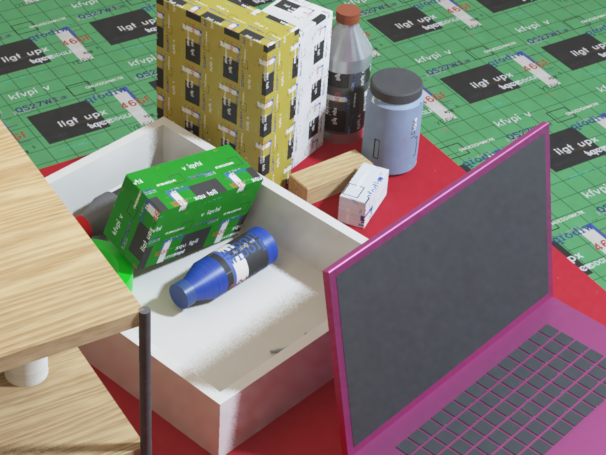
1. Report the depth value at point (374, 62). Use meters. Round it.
4
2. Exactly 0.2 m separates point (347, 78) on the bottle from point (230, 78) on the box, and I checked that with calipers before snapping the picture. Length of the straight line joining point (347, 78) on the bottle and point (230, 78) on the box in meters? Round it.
0.2
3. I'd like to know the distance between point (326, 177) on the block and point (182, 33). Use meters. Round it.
0.3
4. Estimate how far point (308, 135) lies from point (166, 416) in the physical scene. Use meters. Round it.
0.5
